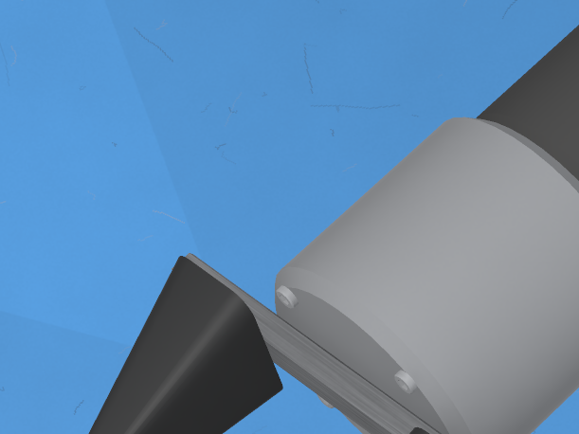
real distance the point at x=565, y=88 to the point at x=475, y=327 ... 2.2 inches.
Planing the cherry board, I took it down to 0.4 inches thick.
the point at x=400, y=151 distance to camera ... 29.9 inches.
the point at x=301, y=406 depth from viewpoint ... 28.9 inches.
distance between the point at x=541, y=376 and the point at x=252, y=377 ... 2.4 inches.
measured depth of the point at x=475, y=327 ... 22.9 inches.
